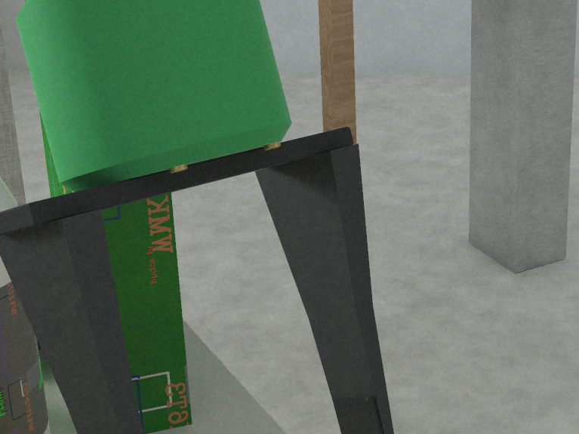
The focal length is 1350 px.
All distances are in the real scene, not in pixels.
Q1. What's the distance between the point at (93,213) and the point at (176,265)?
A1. Approximately 506mm.

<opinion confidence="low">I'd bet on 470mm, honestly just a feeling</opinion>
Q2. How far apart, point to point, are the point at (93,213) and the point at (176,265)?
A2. Around 506mm, point to point.

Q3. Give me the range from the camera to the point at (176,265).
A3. It's roughly 850mm from the lens.

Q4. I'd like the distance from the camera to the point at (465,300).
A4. I'd say 2570mm.

